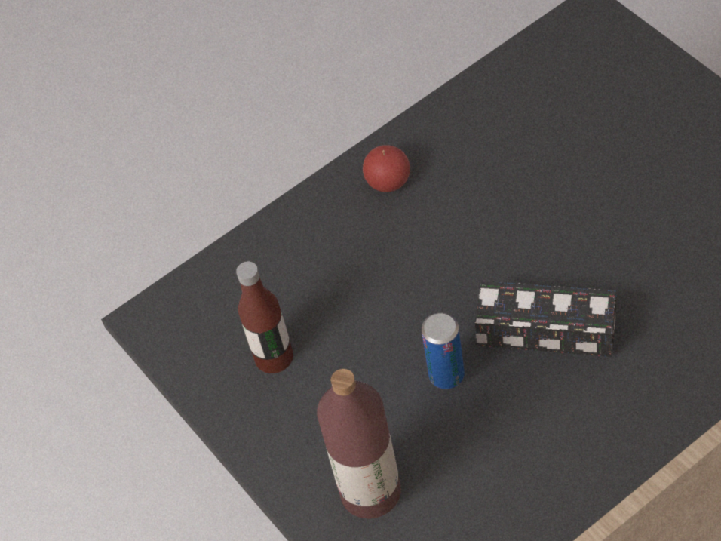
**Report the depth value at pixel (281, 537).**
~9.7 ft

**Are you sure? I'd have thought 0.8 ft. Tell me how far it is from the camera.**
~9.7 ft

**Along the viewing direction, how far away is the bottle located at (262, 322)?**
~7.4 ft

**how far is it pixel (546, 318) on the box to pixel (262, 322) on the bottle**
~1.4 ft

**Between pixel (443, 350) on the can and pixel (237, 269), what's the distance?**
~1 ft

